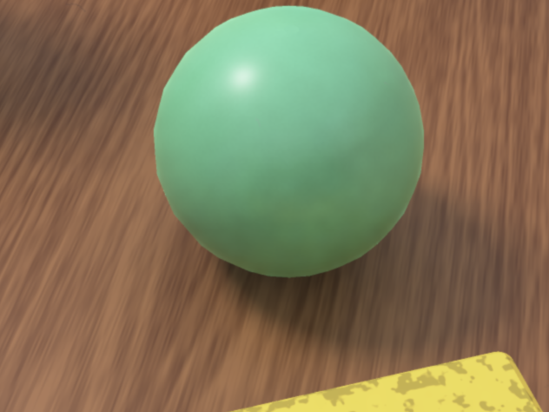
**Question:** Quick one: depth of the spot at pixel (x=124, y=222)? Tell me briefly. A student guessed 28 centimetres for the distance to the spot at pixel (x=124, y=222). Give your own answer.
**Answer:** The depth of the spot at pixel (x=124, y=222) is 33 centimetres.

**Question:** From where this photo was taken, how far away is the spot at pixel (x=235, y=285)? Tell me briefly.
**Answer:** Measured from the camera, the spot at pixel (x=235, y=285) is 31 centimetres away.

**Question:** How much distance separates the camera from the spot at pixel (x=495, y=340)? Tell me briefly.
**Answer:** Measured from the camera, the spot at pixel (x=495, y=340) is 30 centimetres away.

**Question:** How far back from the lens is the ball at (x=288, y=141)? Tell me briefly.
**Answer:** The ball at (x=288, y=141) has a depth from the camera of 27 centimetres.

